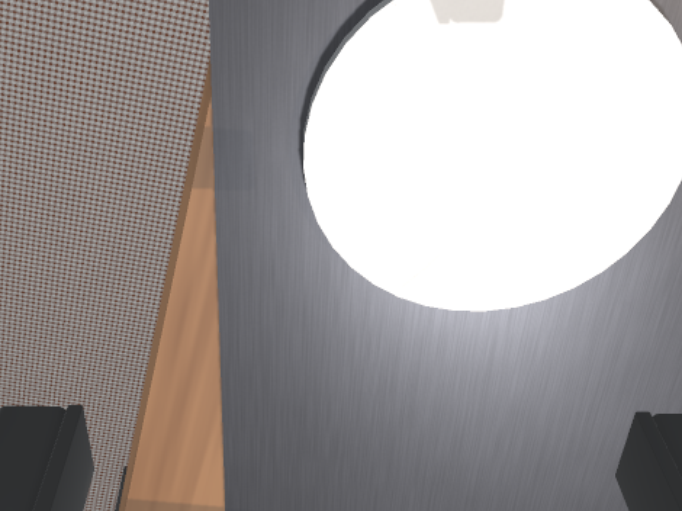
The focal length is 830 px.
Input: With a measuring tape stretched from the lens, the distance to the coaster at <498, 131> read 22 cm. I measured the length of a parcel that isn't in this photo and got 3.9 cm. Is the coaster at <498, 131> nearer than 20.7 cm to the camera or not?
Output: No
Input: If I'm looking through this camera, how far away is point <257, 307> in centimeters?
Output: 25.3
